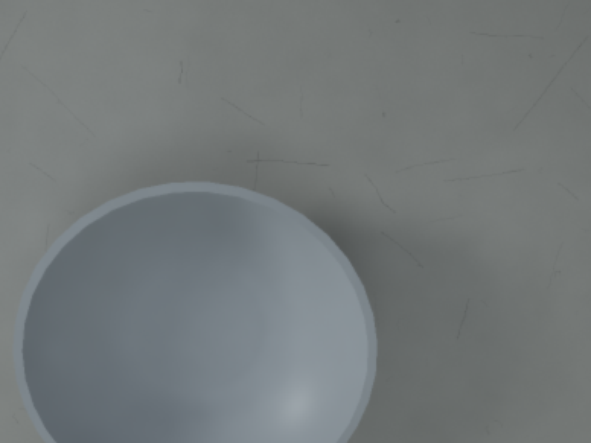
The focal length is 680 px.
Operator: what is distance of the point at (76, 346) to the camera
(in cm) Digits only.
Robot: 23.3
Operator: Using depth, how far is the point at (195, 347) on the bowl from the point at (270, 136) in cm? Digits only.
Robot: 8.1
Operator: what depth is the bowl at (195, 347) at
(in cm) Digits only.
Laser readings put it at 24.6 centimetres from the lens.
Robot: 24.6
